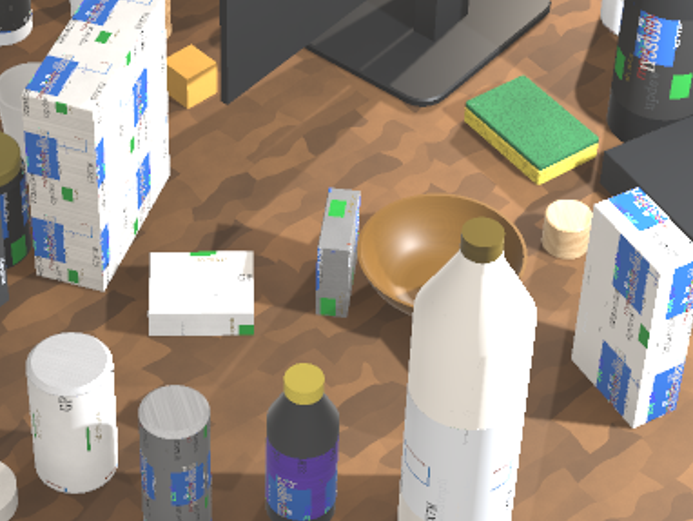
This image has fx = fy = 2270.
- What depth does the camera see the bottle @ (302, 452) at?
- The depth is 1.7 m.
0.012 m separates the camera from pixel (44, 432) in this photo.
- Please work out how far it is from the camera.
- That 0.012 m doesn't fit this picture. I'd estimate 1.74 m.
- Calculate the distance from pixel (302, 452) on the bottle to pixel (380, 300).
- I'd say 0.28 m.
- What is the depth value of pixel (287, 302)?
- About 1.95 m from the camera.
